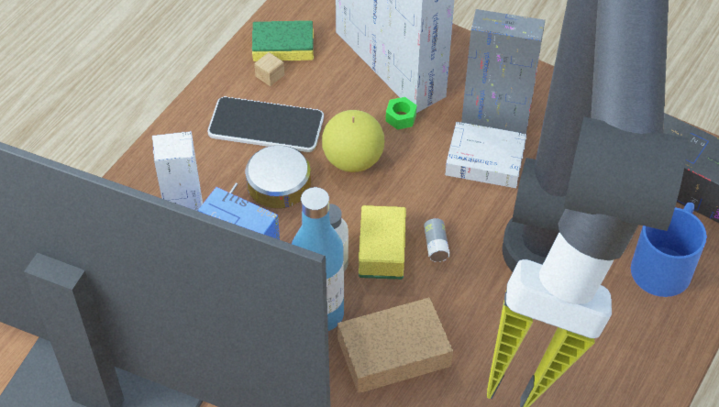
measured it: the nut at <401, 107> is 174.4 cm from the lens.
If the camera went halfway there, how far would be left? 87.2 cm
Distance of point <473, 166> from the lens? about 165.7 cm
